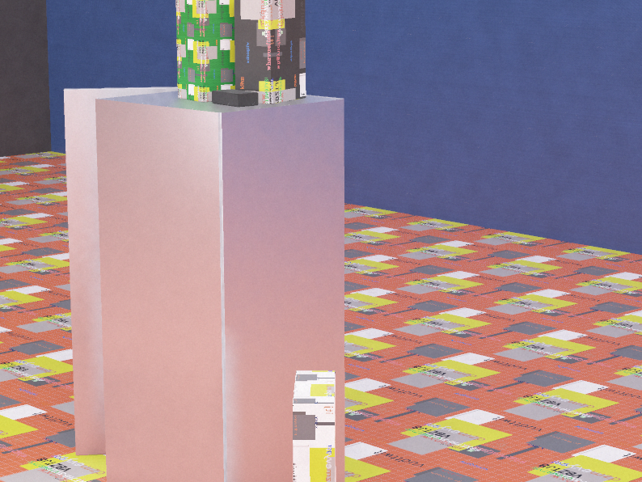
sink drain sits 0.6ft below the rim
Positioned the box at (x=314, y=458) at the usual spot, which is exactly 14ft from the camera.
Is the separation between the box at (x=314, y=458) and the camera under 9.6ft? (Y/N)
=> N.
